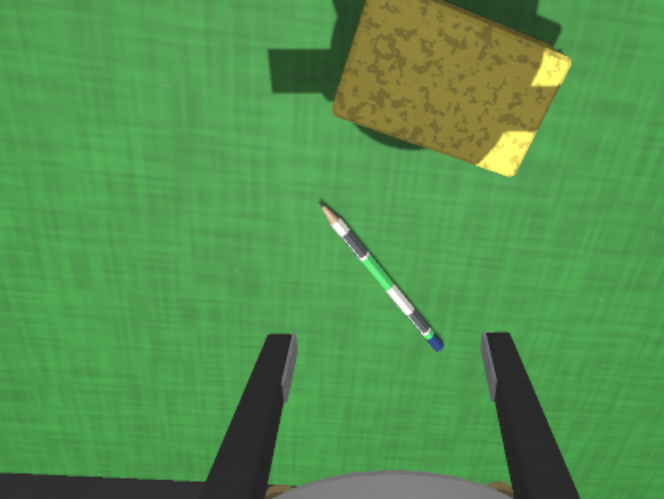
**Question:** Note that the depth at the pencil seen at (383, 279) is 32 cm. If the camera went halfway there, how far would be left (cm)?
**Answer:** 16 cm.

